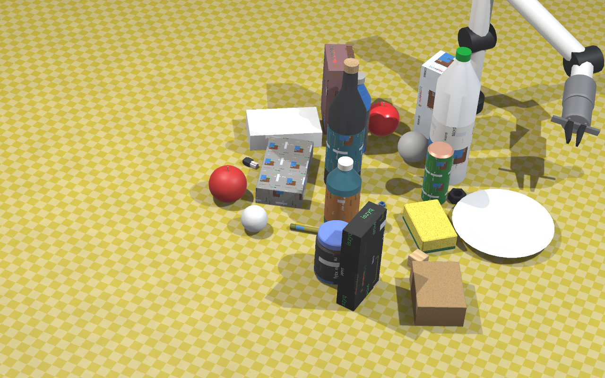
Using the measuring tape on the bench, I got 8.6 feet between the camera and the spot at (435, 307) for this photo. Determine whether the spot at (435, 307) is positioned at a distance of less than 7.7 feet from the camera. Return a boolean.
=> False
